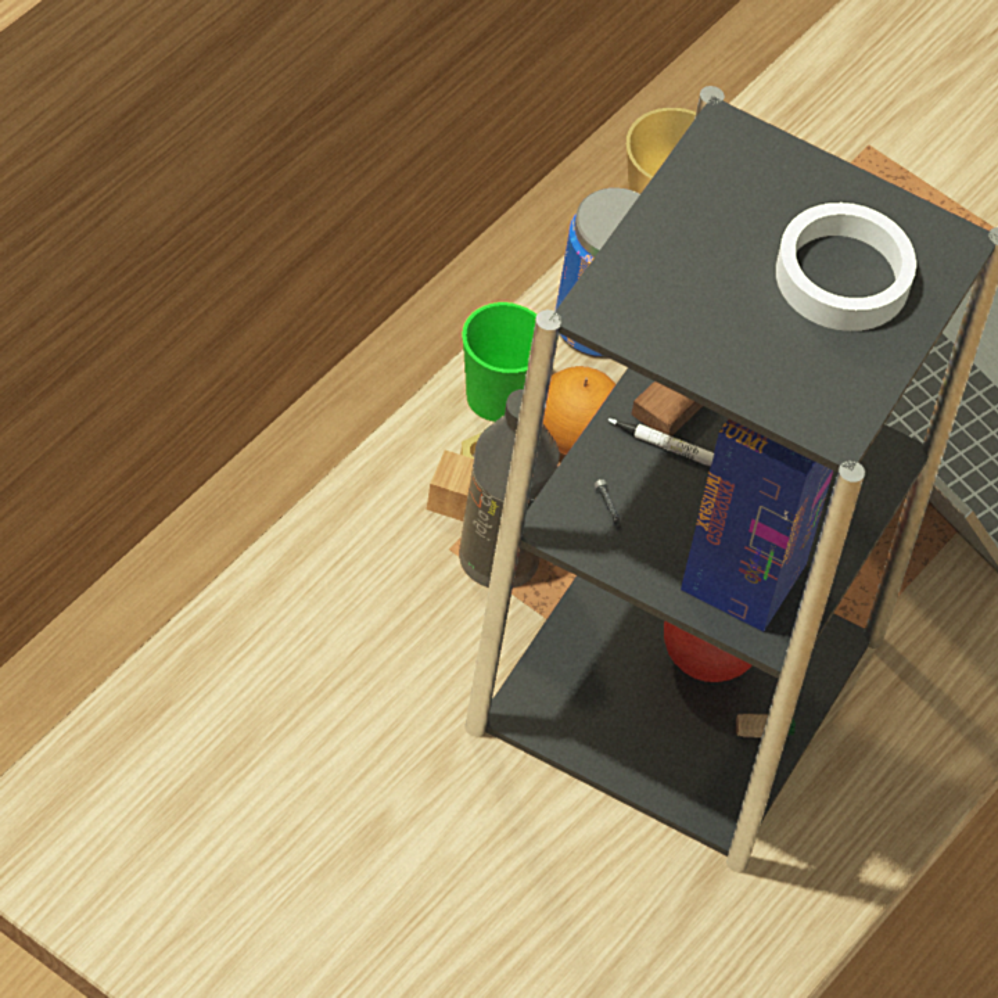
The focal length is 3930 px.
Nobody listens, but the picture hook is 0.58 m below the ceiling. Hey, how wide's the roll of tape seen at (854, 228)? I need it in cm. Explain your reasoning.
Distance from the camera ≈ 272.1 cm
Edges: (781, 251), (911, 283)
Span in pixels = sqrt((911 - 781)^2 + (283 - 251)^2) = 134 px
Physical span = distance from the camera * span in pixels / focal length = 272.1 * 134 / 3930 = 9.3 cm
